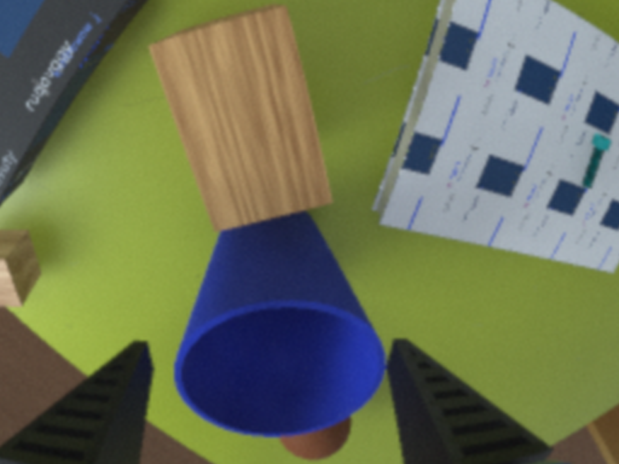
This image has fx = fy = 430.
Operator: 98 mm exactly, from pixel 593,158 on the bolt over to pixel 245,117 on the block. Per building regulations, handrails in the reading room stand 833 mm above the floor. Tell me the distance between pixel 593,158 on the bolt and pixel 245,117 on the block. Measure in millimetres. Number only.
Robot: 98
